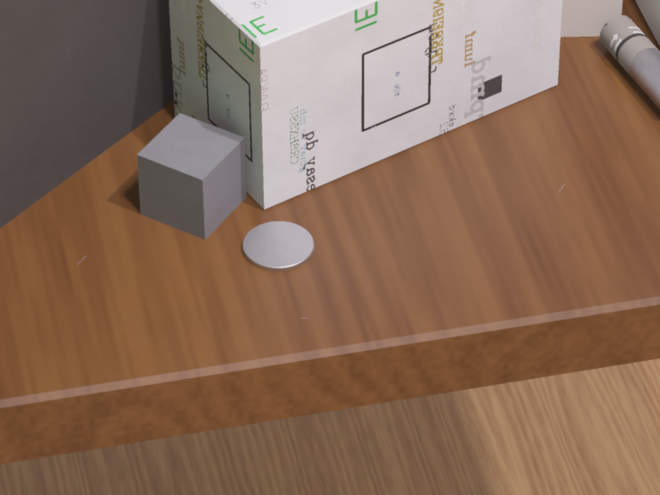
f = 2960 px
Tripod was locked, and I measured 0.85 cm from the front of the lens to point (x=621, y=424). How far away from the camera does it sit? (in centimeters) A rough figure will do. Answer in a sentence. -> I think there's been a mix-up: it looks like 188 cm, not 0.85 cm.
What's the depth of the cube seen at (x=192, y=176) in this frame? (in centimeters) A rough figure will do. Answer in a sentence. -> That's 104 cm.
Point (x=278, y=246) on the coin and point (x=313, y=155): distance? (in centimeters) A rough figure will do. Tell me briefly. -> Around 4 cm.
